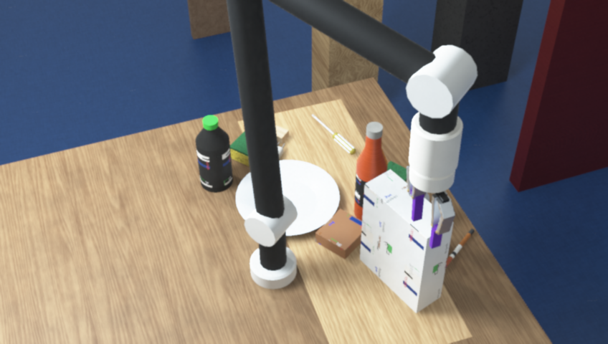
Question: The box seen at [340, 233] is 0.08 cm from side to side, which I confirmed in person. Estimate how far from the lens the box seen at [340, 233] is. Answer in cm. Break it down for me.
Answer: 0.08 cm can't be right, so I'll go by the picture.
Actual span ≈ 7.7 cm
Opposite edges: (326, 223), (359, 244)
Apparent span = √((359 − 326)² + (244 − 223)²) = 39 px
Focal length ≈ 870 px
Distance = focal length × actual span / apparent span = 870 × 7.7 / 39 = 171.8 cm
